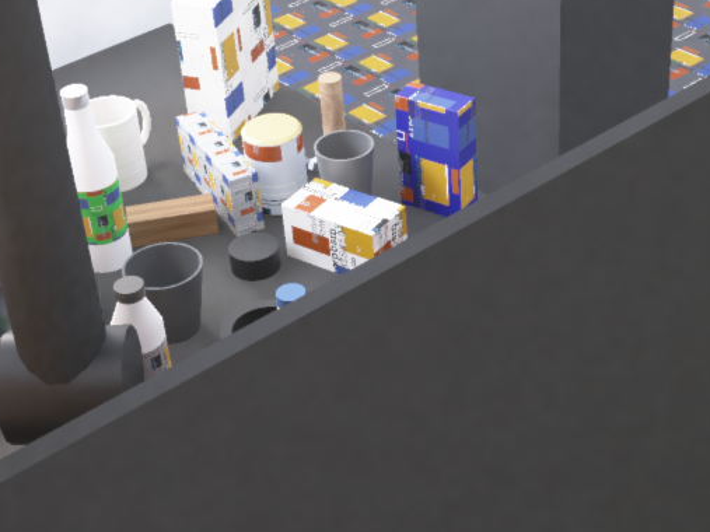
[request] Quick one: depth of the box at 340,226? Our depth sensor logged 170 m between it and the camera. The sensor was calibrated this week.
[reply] I think there's been a mix-up: it looks like 165.3 cm, not 170 m.
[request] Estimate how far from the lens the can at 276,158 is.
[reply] 175.5 cm
